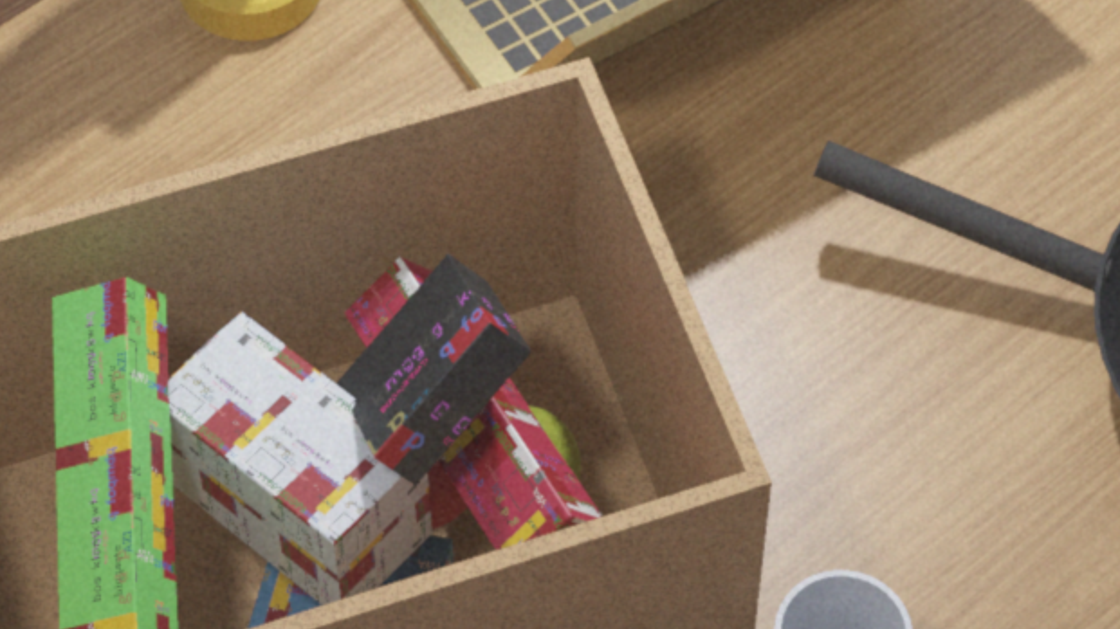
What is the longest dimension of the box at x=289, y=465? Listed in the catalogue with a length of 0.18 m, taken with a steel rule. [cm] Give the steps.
Actual size = 18.0 cm (your figure)
No estimate is needed, so the answer is 18.0 cm.
